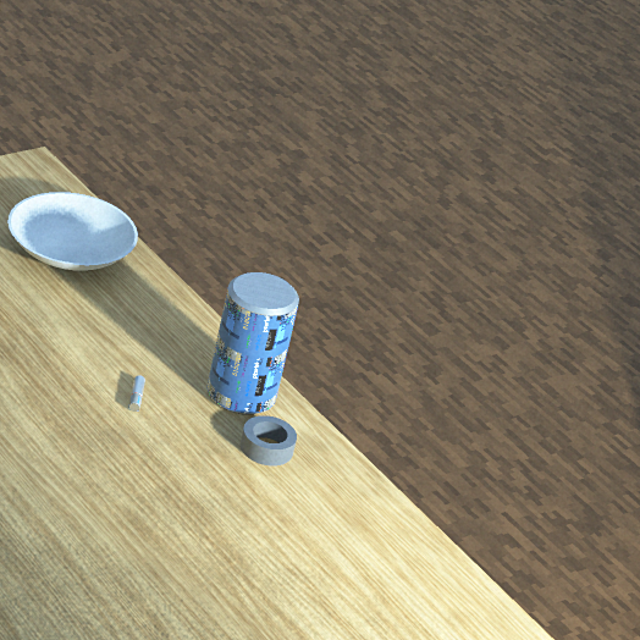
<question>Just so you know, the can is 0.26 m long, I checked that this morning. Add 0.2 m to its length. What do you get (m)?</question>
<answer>0.46 m</answer>
